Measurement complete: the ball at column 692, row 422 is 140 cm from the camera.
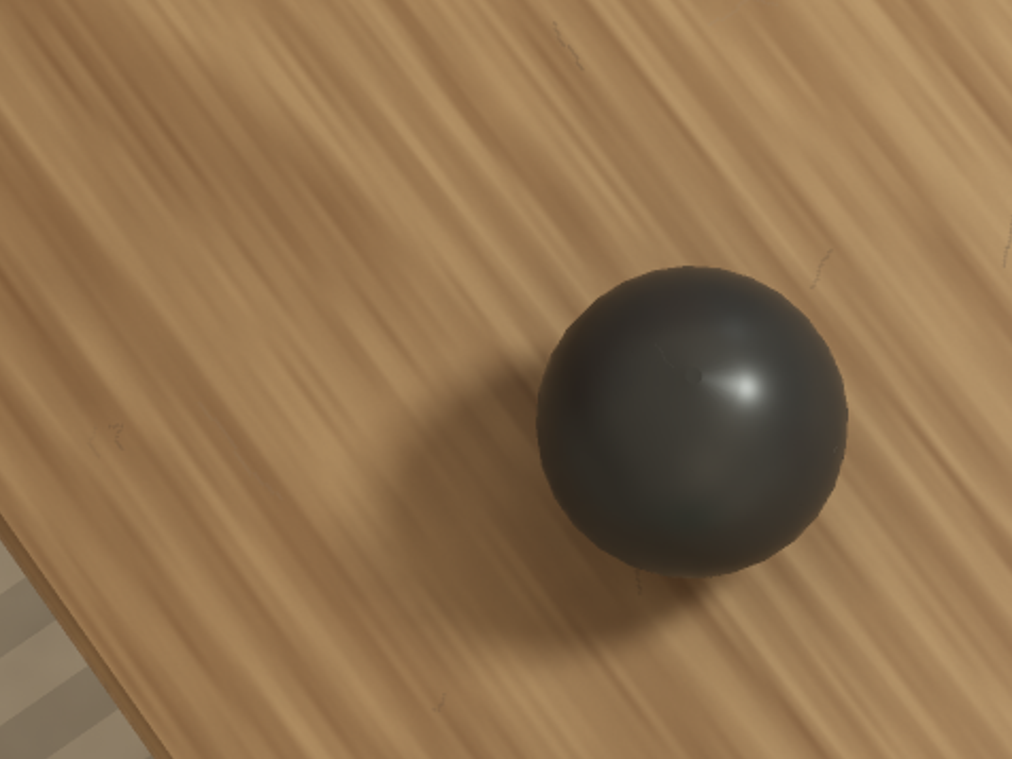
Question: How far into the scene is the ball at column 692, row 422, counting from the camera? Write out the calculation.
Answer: Distance from the camera = 140.0 cm (as stated)
So the depth is 140.0 cm.
